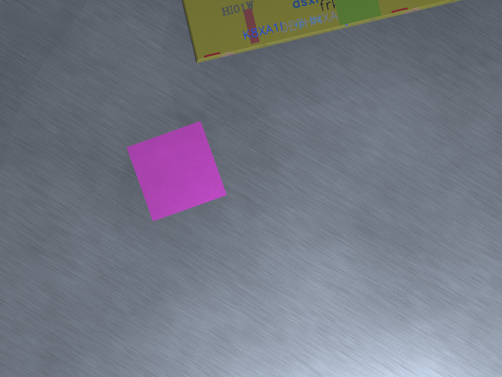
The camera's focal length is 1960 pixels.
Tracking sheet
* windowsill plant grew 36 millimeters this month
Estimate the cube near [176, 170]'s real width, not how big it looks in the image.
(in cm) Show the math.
Distance: about 103.8 cm
Edges: (140, 184), (213, 158)
Apparent size = sqrt((213 - 140)^2 + (184 - 158)^2) = 77 px
Actual size = distance * apparent size / focal length = 103.8 * 77 / 1960 = 4.1 cm
